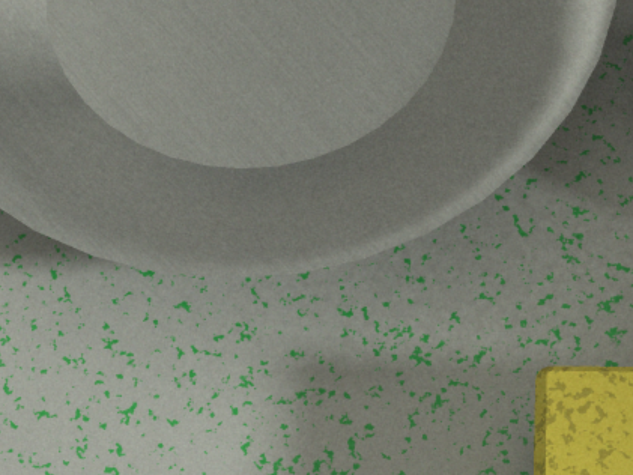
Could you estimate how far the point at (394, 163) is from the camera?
The point at (394, 163) sits 63.2 cm from the camera.
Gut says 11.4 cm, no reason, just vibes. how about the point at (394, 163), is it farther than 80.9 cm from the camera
no
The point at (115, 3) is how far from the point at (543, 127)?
Measured in 3D, the distance from the point at (543, 127) to the point at (115, 3) is 9.4 cm.
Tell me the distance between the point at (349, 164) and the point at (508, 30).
In the real scene, the point at (349, 164) and the point at (508, 30) are separated by 4.2 cm, point to point.
